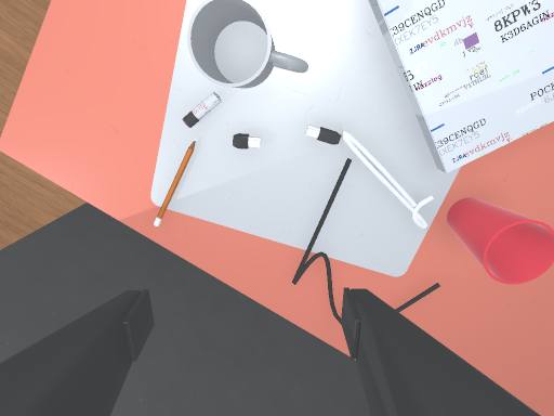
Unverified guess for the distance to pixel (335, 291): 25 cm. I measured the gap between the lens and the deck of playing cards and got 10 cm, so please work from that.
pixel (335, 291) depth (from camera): 47 cm
